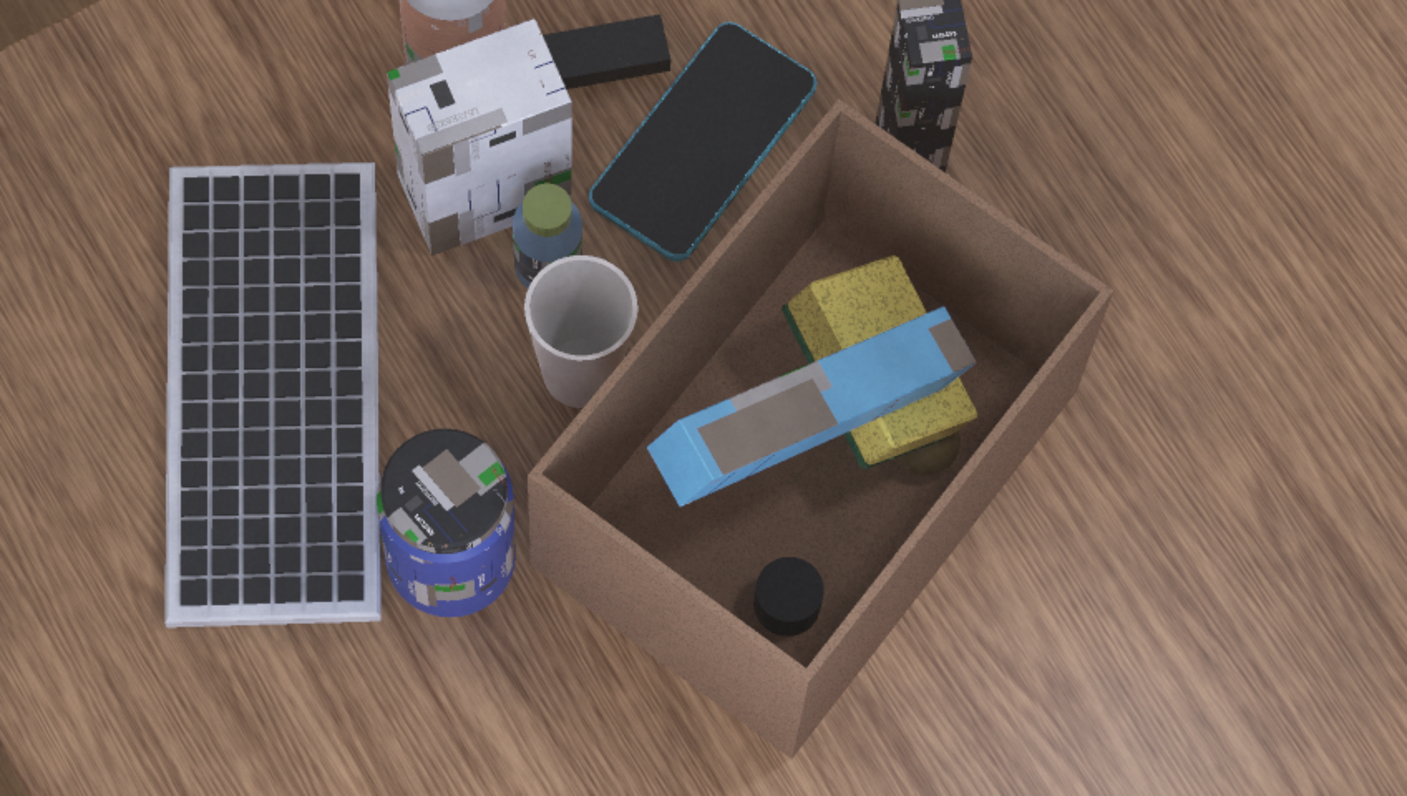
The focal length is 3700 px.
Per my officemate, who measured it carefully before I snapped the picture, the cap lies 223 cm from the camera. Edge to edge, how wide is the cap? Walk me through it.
Distance from the camera = 223.0 cm (from the question)
Edge pixels: (755, 589), (820, 602)
Size in the image = √((820 - 755)² + (602 - 589)²) = 66 px
Real size = distance from the camera · size in the image / focal length = 223.0 · 66 / 3700 = 4.0 cm
